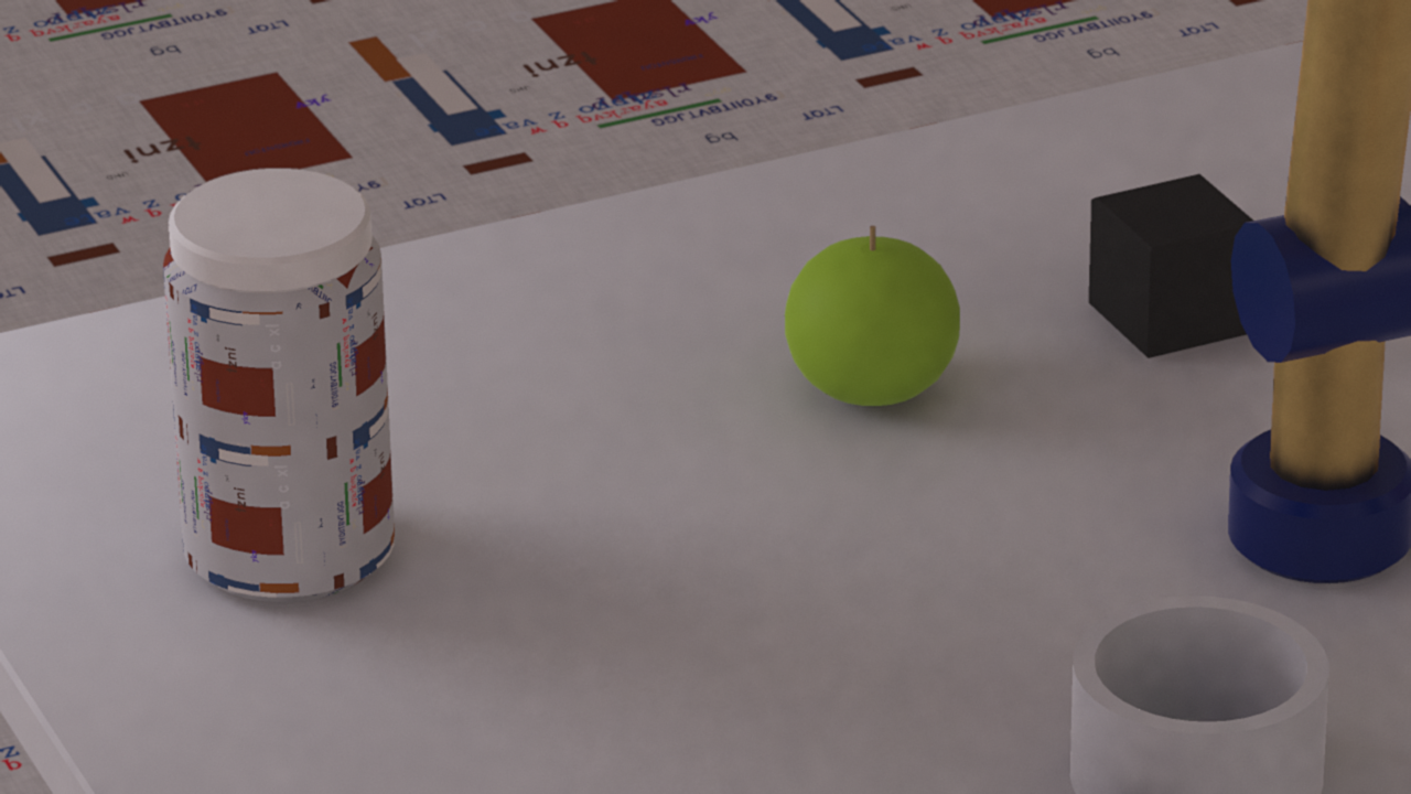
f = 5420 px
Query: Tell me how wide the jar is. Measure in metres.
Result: Maybe 0.08 meters.
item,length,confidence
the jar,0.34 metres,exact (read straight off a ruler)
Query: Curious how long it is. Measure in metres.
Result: 0.34 meters end to end.
